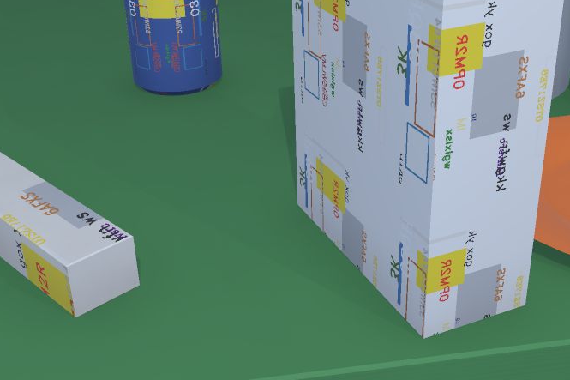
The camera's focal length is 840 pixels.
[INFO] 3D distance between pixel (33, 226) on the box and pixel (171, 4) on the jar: 276mm.
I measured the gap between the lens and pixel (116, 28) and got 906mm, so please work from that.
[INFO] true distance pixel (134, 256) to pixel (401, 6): 206mm.
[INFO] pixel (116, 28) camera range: 906mm.
